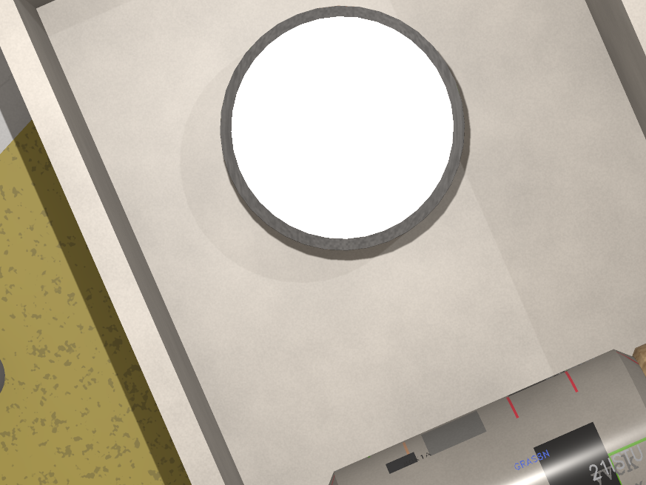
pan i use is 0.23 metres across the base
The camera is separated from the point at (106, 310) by 1.28 metres.
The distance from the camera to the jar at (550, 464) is 1.21 metres.
